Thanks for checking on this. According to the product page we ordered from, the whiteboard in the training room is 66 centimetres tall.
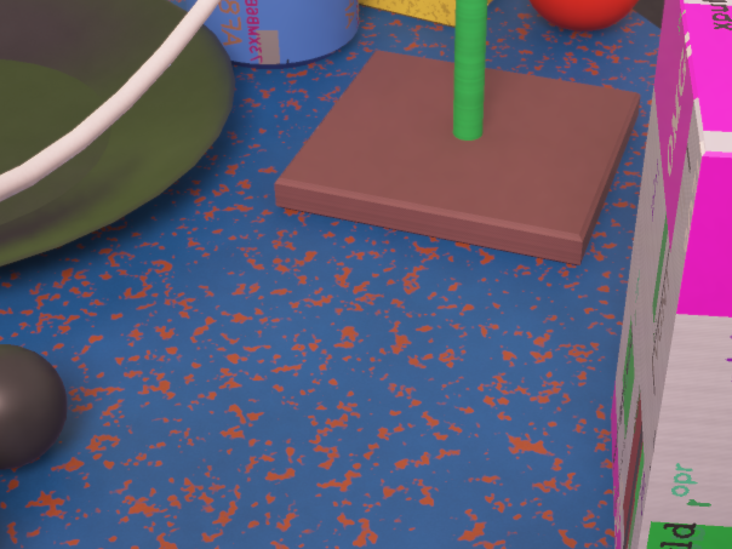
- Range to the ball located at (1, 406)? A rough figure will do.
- 40 centimetres
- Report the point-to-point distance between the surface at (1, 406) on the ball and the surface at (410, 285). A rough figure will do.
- 16 centimetres
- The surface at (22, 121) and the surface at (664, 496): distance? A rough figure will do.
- 38 centimetres
